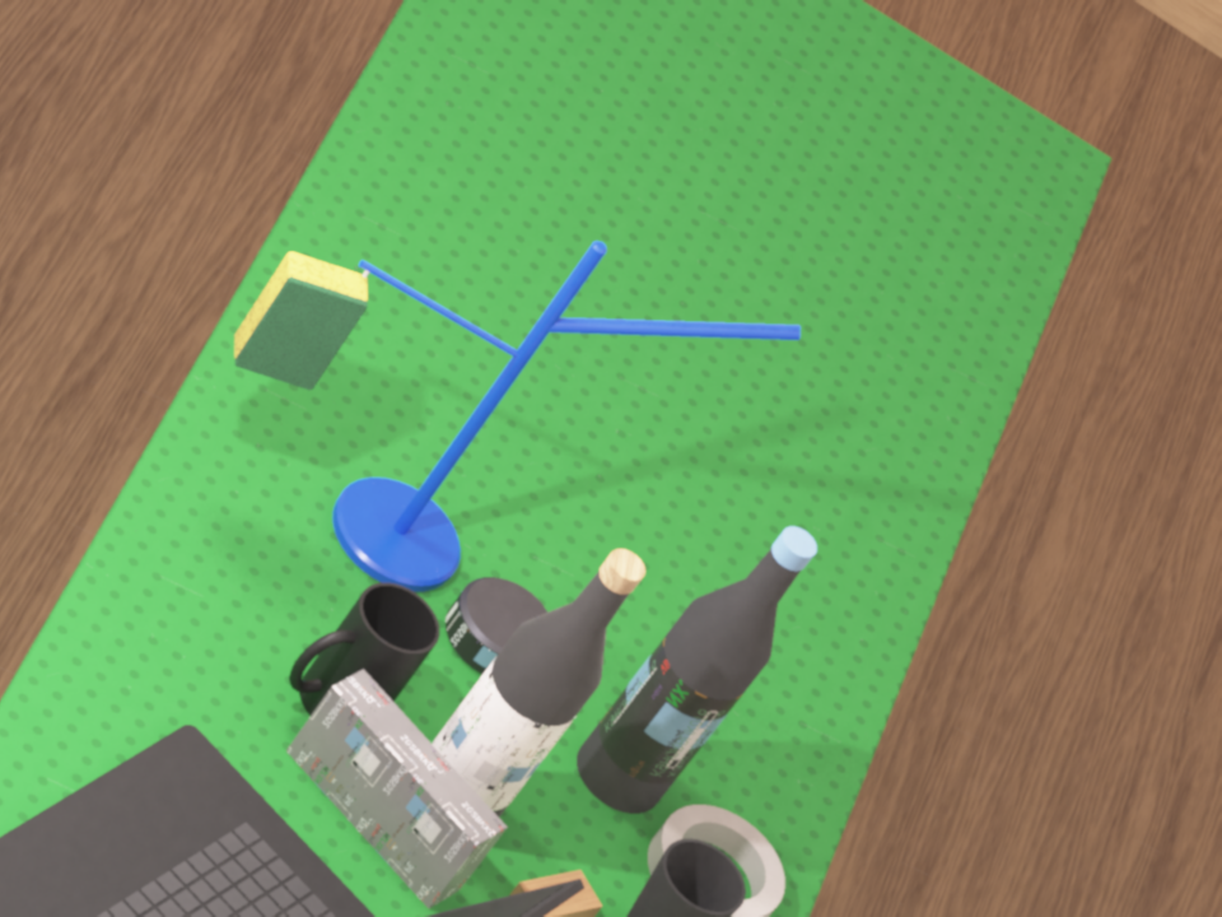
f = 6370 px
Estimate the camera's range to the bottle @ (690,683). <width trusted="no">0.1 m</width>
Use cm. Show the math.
True span ≈ 7.5 cm
Endpoints: (664, 636), (741, 695)
Span in pixels = √((741 - 664)² + (695 - 636)²) = 97 px
Depth = focal length × true span / span in pixels = 6370 × 7.5 / 97 = 492.5 cm
